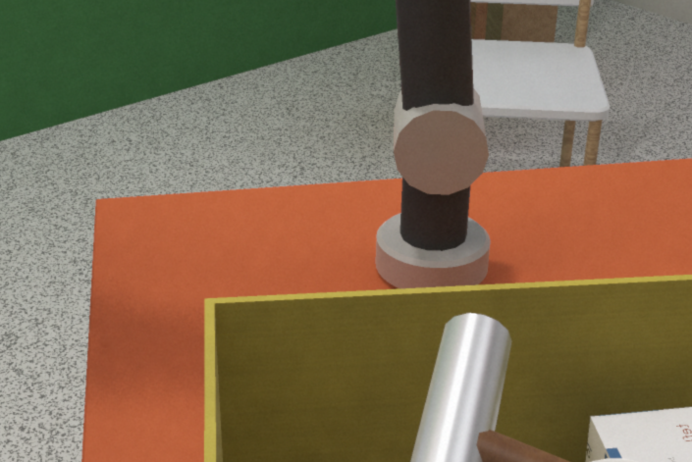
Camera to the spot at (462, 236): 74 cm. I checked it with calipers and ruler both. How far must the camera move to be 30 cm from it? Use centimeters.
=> 44
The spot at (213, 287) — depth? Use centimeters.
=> 74.2
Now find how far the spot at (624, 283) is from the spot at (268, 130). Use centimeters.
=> 229
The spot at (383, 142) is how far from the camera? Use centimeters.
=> 263.2
